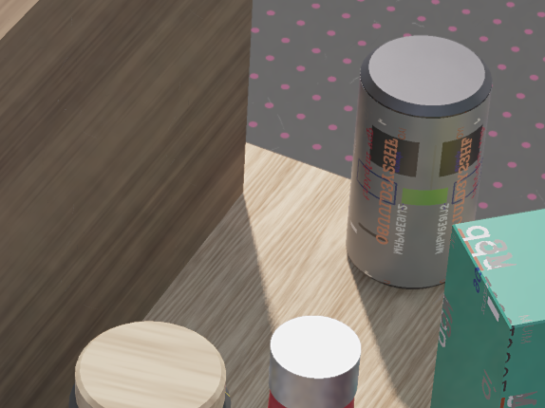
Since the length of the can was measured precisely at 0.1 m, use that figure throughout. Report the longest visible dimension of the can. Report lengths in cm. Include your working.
Real size: about 10.0 cm, as given
There's nothing to calculate: the length is 10.0 cm.
